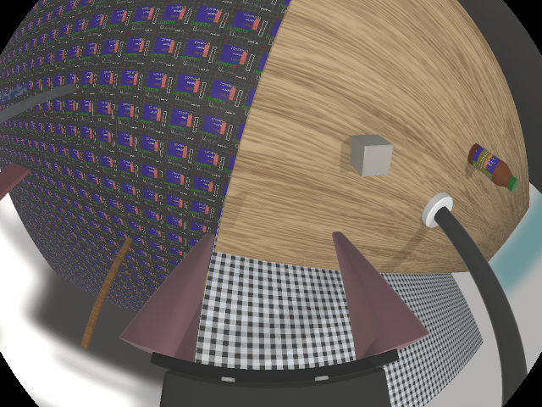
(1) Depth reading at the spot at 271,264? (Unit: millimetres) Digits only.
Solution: 672
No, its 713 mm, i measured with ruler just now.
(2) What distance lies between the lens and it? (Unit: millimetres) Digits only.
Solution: 713
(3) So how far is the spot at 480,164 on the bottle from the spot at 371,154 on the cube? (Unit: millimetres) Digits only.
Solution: 322
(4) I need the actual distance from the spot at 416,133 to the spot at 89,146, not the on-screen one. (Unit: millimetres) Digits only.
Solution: 1930
